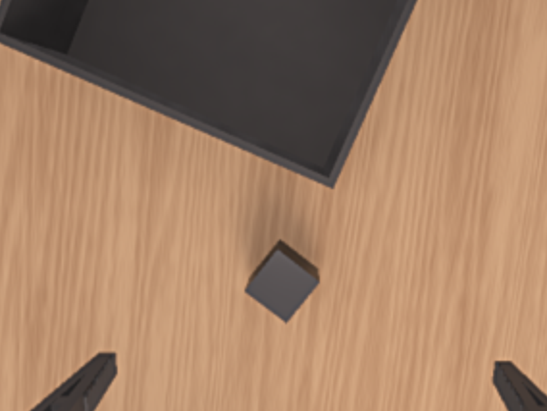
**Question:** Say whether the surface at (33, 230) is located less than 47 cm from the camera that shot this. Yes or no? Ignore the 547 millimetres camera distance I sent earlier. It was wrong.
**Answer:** yes

